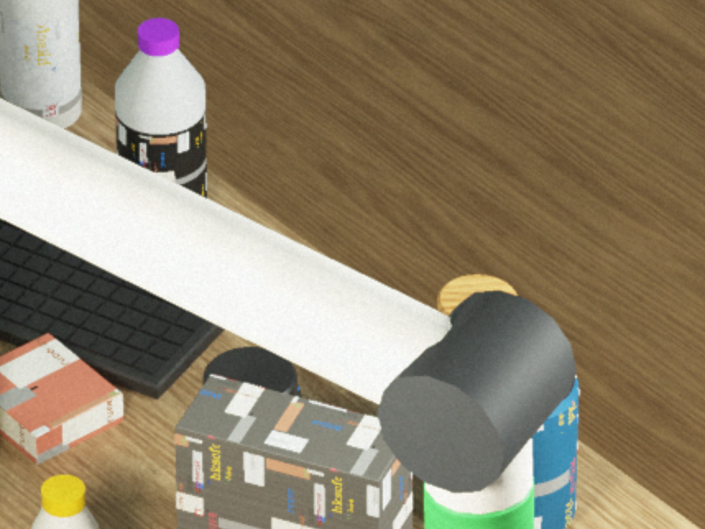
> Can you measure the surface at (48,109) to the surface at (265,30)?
They're about 133 centimetres apart.
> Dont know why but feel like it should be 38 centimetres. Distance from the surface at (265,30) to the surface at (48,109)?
133 centimetres
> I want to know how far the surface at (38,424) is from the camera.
It's 443 centimetres away.
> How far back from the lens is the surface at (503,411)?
The depth is 378 centimetres.
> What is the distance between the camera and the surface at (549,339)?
Around 382 centimetres.
